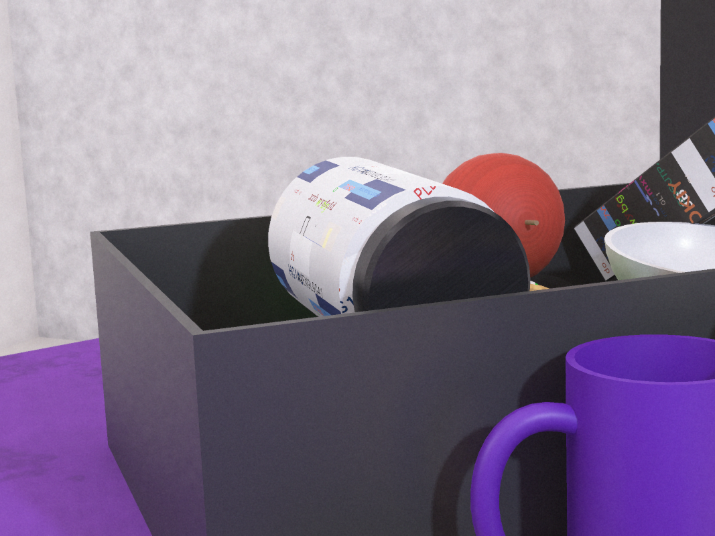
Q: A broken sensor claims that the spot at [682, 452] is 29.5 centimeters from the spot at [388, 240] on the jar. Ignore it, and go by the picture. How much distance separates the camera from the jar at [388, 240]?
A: 43.8 centimeters
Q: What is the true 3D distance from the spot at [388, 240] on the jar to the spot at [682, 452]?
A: 12.9 centimeters
